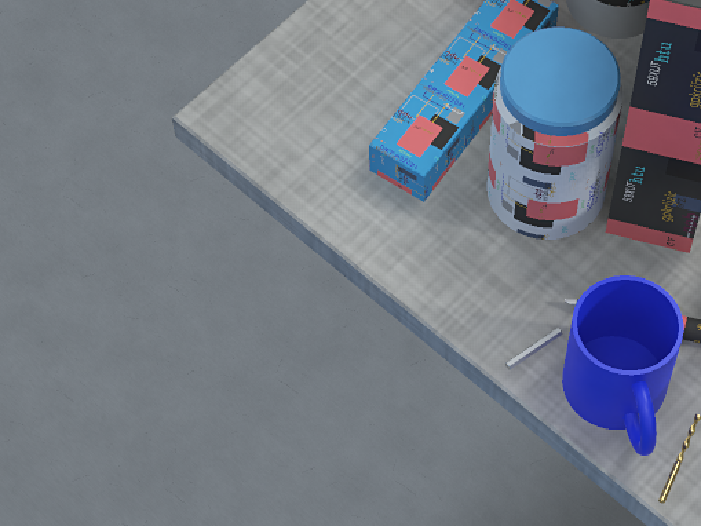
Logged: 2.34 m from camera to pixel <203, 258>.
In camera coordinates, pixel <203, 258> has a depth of 2.34 m.
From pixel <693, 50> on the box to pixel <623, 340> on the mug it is 0.25 m.
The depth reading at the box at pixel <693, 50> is 1.12 m.
